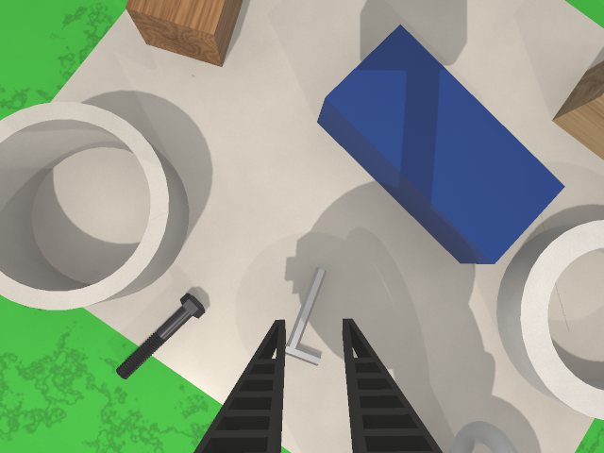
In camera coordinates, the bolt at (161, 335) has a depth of 224 mm.
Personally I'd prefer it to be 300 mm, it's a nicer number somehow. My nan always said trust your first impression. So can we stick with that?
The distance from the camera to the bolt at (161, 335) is 224 mm.
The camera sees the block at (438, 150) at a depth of 212 mm.
